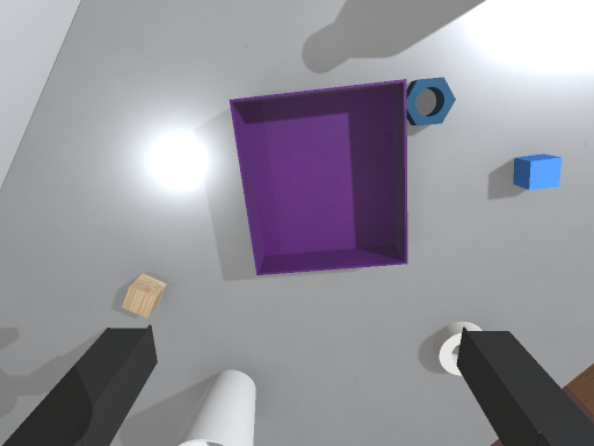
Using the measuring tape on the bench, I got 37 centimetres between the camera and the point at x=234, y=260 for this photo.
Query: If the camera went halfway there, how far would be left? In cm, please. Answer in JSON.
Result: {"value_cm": 18.5}
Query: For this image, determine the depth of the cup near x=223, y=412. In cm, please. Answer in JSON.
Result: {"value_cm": 34.7}
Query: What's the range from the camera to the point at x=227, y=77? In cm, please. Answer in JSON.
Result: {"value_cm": 31.3}
